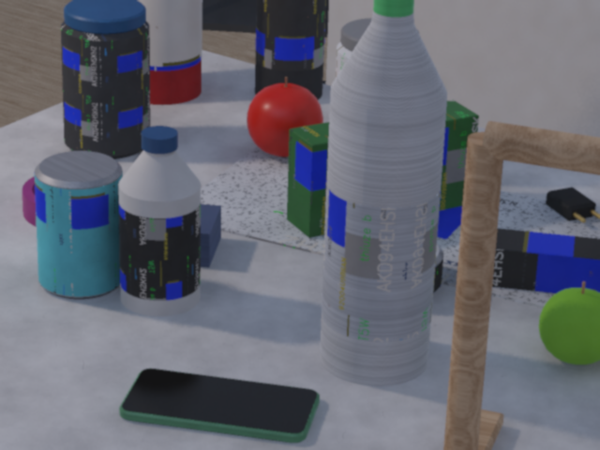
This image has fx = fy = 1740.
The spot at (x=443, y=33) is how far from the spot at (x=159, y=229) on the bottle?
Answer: 0.88 metres.
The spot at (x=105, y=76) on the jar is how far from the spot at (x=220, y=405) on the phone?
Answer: 0.5 metres.
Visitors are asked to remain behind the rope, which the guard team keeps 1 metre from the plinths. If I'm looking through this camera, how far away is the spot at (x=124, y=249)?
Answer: 1.45 metres.
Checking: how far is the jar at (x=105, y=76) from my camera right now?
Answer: 1.71 metres.
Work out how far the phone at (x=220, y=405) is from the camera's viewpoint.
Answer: 1.32 metres.
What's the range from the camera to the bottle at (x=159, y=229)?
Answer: 1.43 metres.
